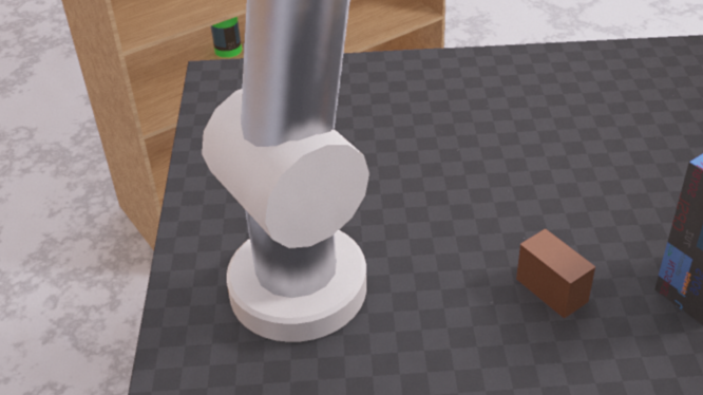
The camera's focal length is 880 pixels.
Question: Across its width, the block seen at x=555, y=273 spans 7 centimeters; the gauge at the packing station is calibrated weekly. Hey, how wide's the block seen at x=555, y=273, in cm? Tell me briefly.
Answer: 7 centimetres, going by the figure you gave.

